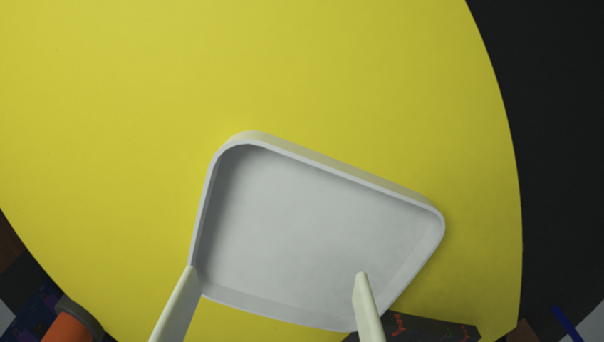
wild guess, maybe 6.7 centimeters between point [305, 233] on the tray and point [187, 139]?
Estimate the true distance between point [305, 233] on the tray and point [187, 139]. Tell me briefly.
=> I'd say 10.9 centimeters.
